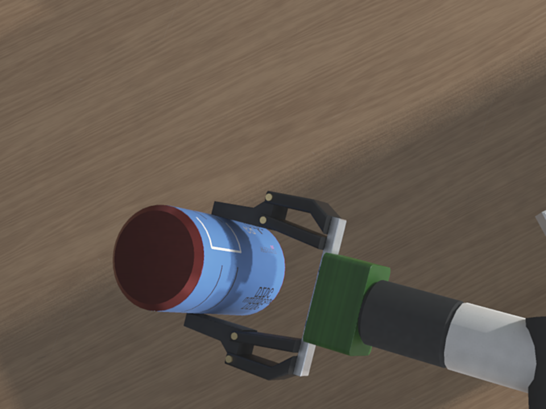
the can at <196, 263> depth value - 0.676 metres.
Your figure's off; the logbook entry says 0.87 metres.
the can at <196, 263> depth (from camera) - 0.87 metres.
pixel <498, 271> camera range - 2.268 metres.
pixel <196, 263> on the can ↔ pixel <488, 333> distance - 0.228 metres.
